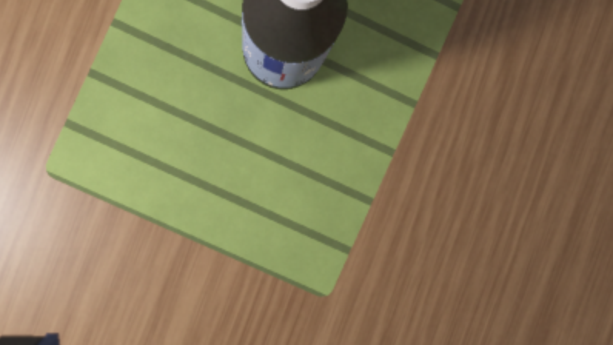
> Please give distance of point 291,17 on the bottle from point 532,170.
approx. 28 centimetres
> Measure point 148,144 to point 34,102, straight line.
approx. 9.5 centimetres
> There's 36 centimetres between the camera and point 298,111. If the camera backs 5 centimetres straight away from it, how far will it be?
41 centimetres
